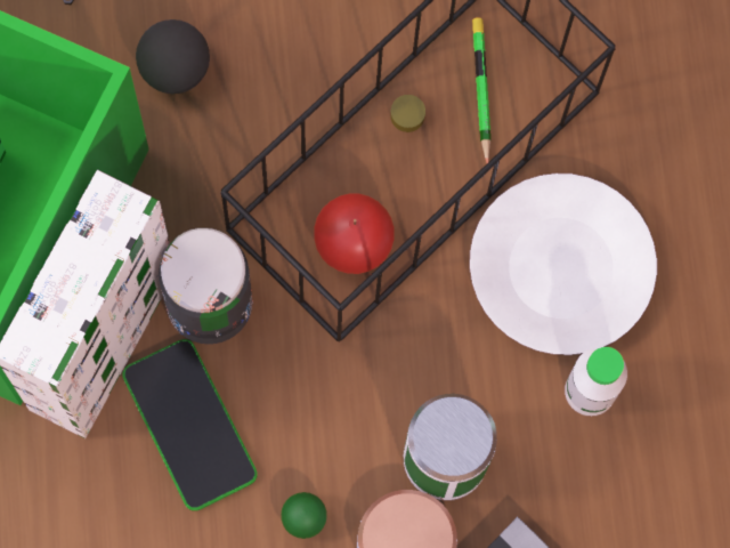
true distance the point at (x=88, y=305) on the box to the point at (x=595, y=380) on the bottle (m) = 0.4
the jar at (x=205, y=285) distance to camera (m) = 1.9
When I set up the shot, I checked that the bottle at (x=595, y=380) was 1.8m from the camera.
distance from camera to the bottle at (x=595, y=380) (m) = 1.8
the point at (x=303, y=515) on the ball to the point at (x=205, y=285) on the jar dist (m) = 0.2
